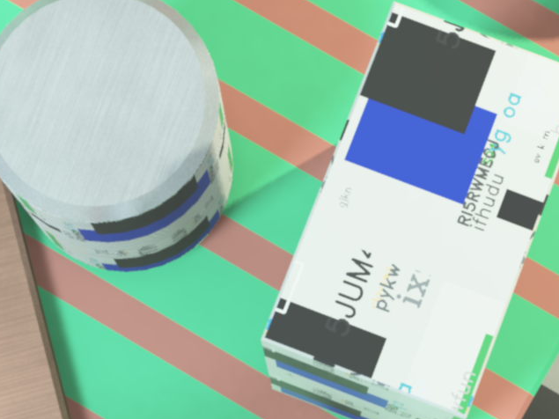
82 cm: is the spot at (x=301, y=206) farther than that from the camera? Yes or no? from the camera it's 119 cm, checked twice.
Yes.
